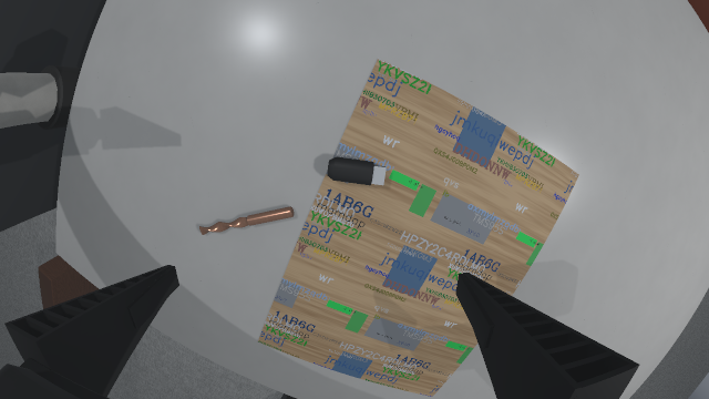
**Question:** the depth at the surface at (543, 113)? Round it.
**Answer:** approximately 28 centimeters

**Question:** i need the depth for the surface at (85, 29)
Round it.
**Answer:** approximately 33 centimeters

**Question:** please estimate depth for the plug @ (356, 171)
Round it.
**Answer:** approximately 28 centimeters

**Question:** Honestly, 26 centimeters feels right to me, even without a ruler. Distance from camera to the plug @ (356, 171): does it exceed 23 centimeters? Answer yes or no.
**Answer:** yes

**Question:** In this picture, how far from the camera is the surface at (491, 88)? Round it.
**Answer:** approximately 27 centimeters

